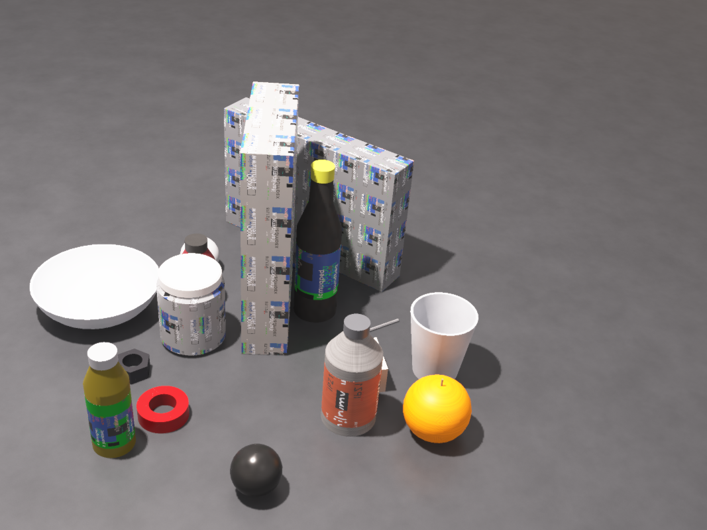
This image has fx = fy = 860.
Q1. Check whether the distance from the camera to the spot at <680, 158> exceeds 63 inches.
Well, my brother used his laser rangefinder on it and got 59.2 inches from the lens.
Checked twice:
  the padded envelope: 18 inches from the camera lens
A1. No

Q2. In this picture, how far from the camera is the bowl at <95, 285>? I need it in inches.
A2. 43

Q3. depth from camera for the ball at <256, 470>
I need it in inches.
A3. 32.2

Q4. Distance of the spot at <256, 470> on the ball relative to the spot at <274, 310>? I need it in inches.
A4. 8.4

